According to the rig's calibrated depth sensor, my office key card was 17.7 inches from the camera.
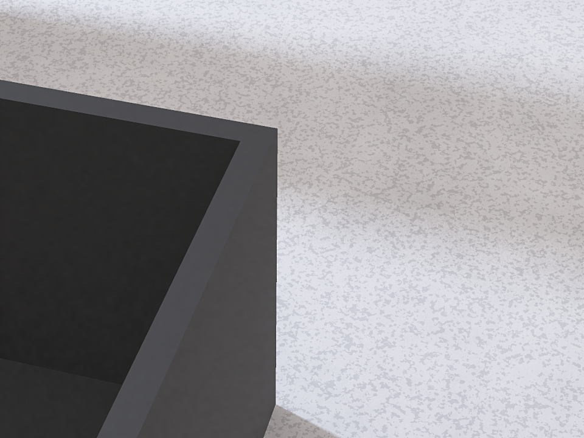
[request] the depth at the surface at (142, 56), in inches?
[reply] Approximately 24.1 inches.
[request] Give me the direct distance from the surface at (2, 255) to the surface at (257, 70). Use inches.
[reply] 8.2 inches or so.
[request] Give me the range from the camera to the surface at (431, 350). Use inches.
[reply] 18.8 inches.
